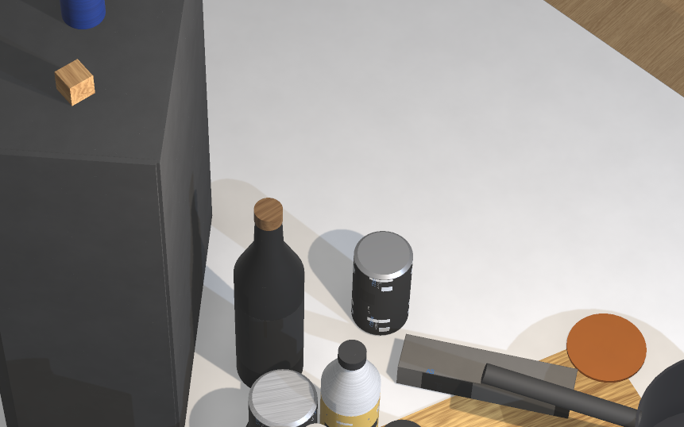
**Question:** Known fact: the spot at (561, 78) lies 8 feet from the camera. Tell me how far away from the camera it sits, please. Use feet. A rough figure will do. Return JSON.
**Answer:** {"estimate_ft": 8}

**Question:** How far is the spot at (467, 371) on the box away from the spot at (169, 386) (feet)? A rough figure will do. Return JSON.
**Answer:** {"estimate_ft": 1}

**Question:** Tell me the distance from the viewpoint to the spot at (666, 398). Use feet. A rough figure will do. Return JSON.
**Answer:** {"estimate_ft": 7}

